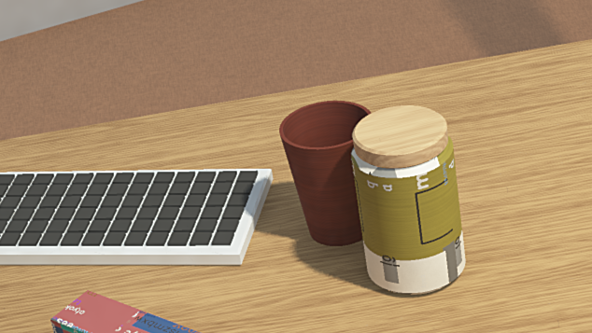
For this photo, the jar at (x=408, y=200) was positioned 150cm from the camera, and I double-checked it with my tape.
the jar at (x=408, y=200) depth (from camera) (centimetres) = 150
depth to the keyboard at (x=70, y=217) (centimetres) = 171
